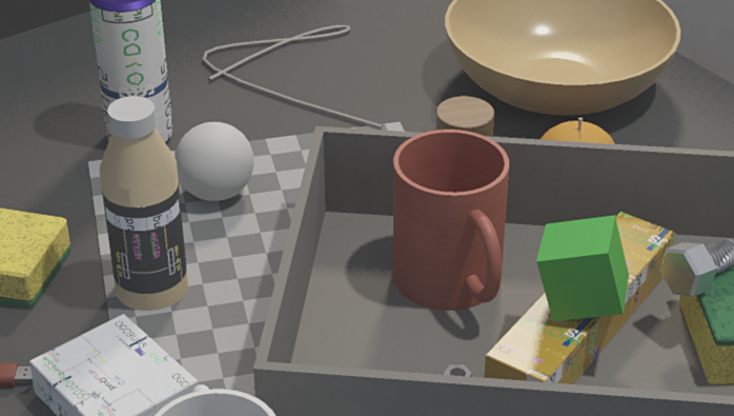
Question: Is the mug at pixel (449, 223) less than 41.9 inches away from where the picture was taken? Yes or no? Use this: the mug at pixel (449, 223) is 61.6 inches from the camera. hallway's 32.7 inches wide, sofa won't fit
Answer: No

